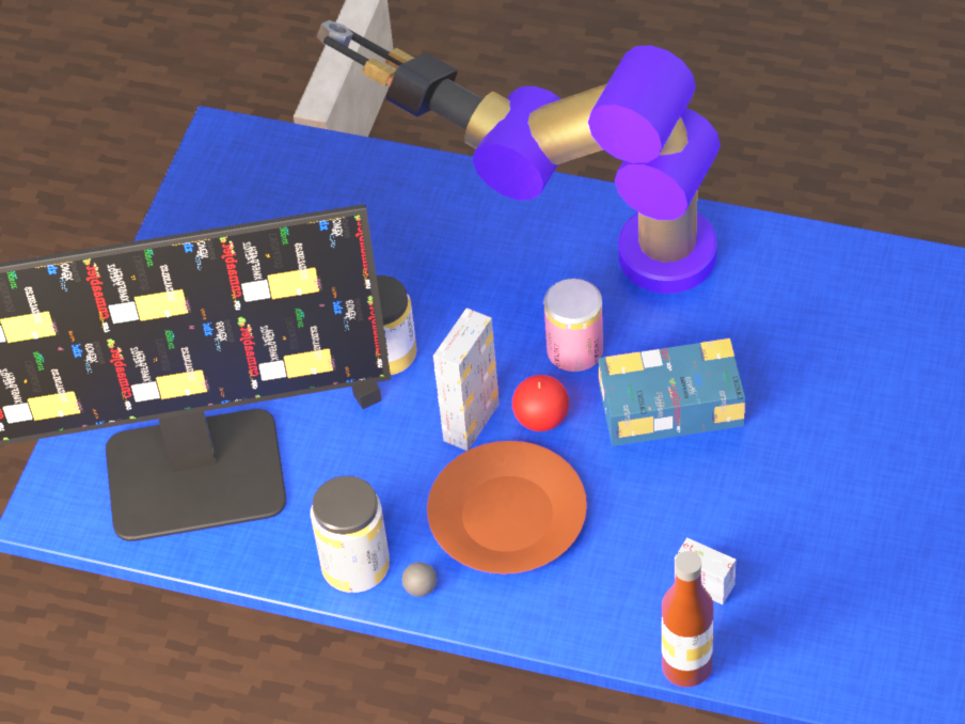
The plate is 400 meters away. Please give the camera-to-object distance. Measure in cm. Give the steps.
400 meters can't be right, so I'll go by the picture.
Physical size ~ 19.9 cm
Opposite edges: (427, 507), (586, 507)
Size in pixels = 586 - 427 = 159 px
Focal length ~ 2550 px
Distance = focal length * physical size / size in pixels = 2550 * 19.9 / 159 = 319.2 cm
